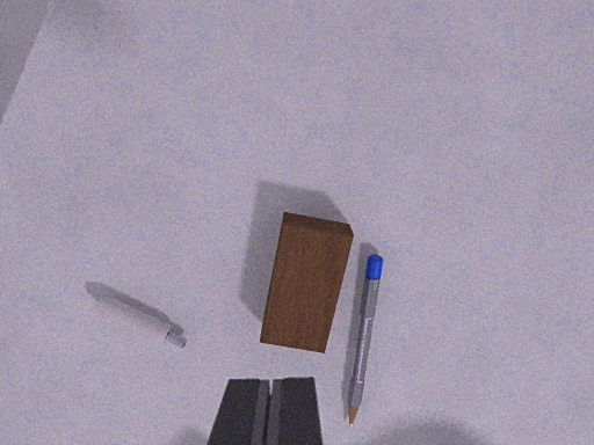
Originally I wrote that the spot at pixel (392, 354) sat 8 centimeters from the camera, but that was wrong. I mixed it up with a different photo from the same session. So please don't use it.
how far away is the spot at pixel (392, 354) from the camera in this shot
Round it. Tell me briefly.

Close to 23 centimeters.

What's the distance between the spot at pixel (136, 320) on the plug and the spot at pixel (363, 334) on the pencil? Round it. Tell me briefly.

Estimated: 12 centimeters.

